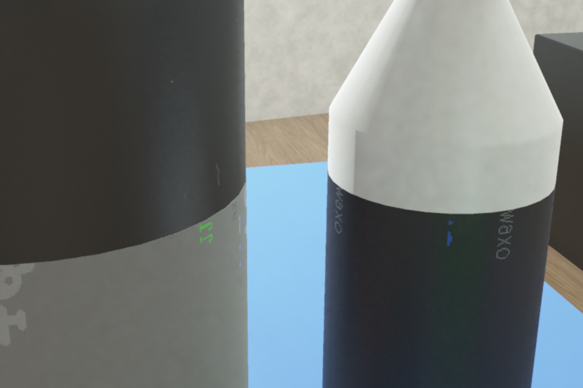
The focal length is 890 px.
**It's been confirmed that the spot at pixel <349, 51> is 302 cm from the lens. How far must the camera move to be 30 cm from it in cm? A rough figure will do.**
272 cm

